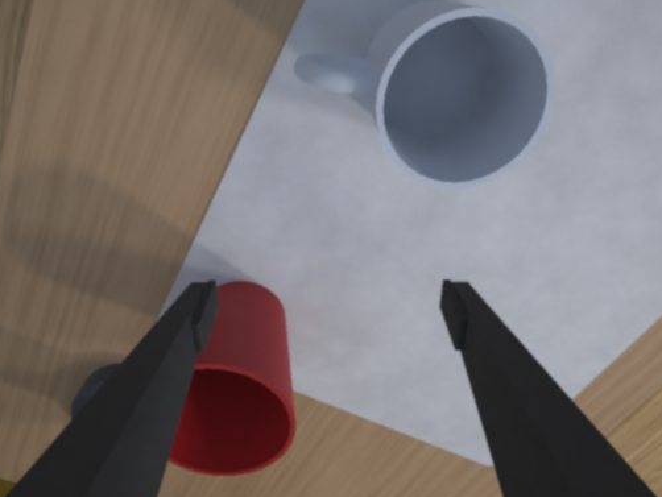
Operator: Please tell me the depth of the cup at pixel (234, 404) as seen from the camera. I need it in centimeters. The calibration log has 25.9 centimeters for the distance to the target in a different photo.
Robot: 32.1 centimeters
